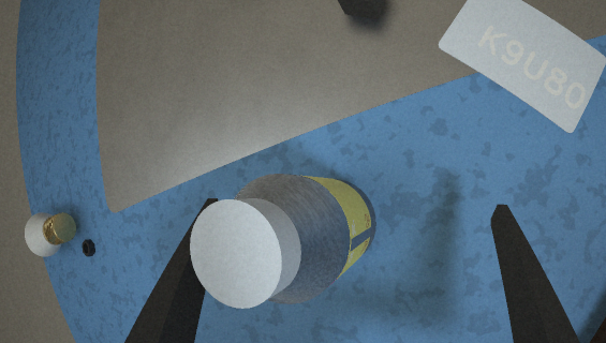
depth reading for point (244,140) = 198 millimetres
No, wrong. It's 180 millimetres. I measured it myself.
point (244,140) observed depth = 180 millimetres
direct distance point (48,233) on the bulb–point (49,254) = 35 millimetres
